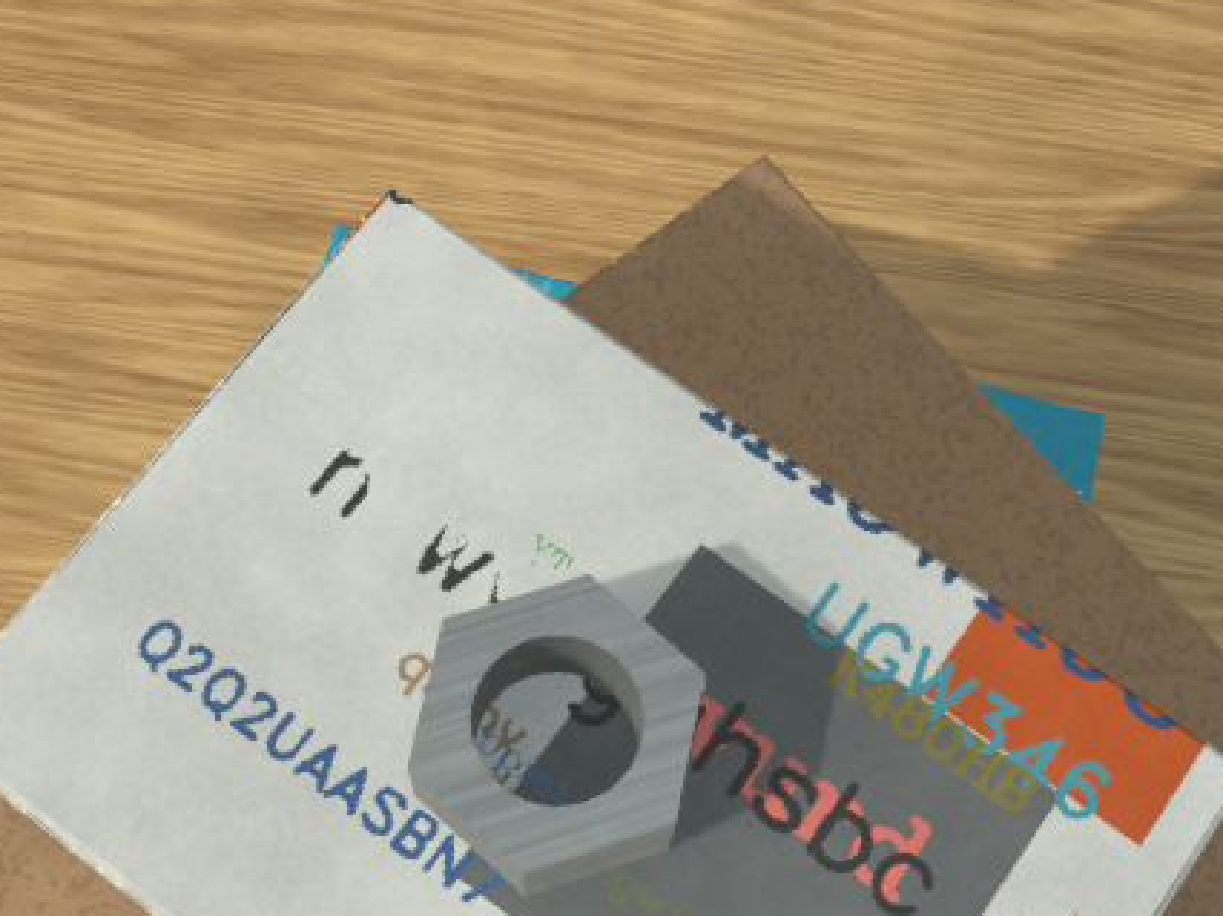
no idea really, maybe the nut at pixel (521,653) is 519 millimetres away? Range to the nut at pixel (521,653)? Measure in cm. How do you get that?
Physical size ~ 2.5 cm
Edge pixels: (422, 703), (685, 765)
Size in pixels = sqrt((685 - 422)**2 + (765 - 703)**2) = 270 px
Focal length ~ 2090 px
Depth = focal length * physical size / size in pixels = 2090 * 2.5 / 270 = 19.4 cm
